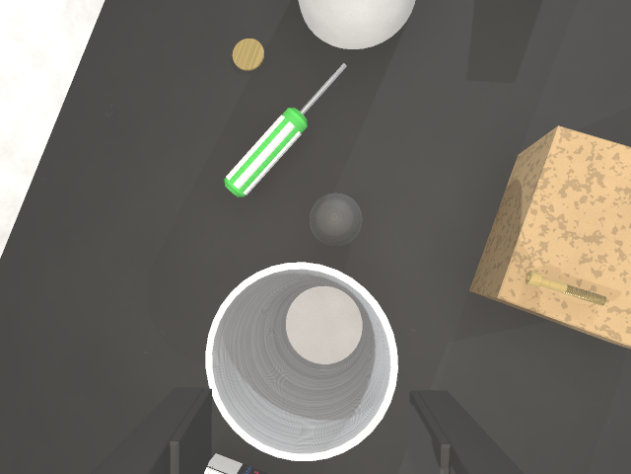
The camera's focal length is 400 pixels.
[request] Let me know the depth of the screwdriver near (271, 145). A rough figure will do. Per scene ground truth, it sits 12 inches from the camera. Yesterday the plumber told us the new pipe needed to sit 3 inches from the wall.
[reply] 12 inches.
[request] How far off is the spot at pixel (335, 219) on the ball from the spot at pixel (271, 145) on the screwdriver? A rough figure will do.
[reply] 3 inches.
